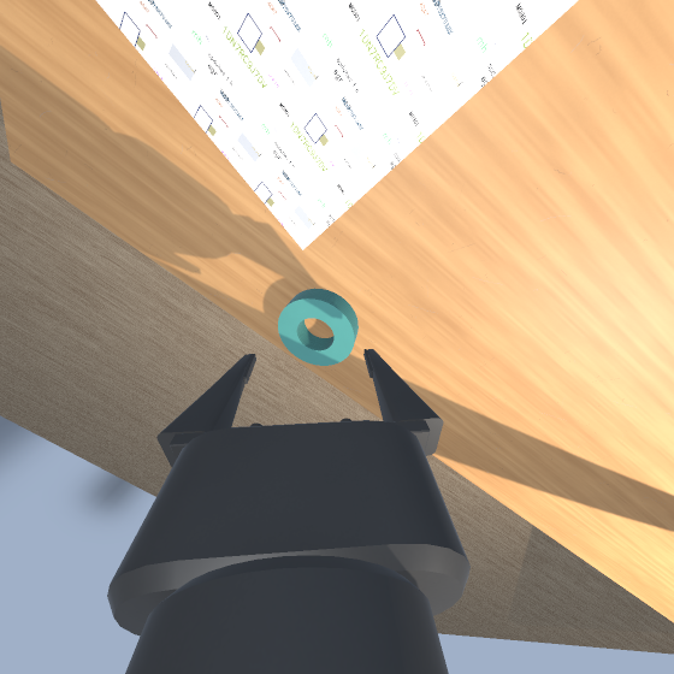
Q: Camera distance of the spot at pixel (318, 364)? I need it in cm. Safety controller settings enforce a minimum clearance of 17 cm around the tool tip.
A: 23 cm
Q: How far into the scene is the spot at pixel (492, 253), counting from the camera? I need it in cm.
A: 16.6 cm
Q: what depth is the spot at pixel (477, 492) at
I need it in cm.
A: 163.4 cm
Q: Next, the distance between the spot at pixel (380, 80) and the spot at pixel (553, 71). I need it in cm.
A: 7.9 cm
